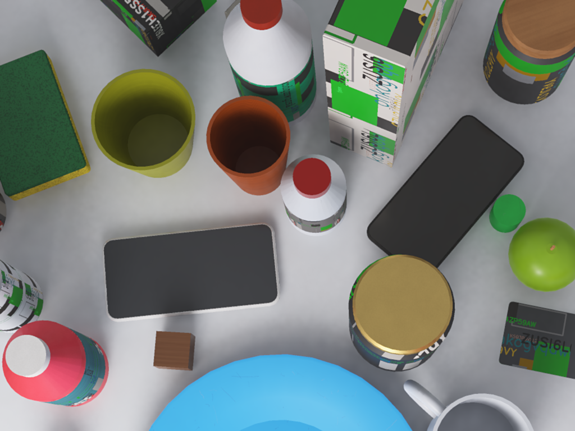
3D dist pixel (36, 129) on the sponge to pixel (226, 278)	21 centimetres.
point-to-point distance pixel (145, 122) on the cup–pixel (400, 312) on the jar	32 centimetres.
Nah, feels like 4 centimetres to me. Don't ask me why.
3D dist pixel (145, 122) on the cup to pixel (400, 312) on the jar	32 centimetres.
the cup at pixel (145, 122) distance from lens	107 centimetres.
